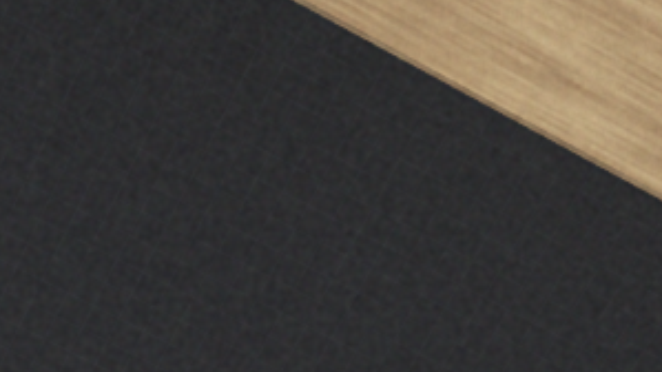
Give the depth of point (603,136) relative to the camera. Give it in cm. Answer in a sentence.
The z-distance from the camera to point (603,136) is 30.1 cm.
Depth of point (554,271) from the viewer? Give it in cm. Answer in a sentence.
The distance from the camera to point (554,271) is 121.7 cm.
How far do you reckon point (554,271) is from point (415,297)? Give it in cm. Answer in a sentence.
Taking depth into account, point (554,271) and point (415,297) are 17.3 cm apart.
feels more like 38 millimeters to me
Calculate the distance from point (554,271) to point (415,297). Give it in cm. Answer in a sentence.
Going straight from point (554,271) to point (415,297) covers 17.3 cm.
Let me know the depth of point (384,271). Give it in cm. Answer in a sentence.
Point (384,271) has a depth from the camera of 123.7 cm.
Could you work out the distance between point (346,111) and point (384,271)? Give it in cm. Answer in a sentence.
The Euclidean distance from point (346,111) to point (384,271) measures 20.3 cm.
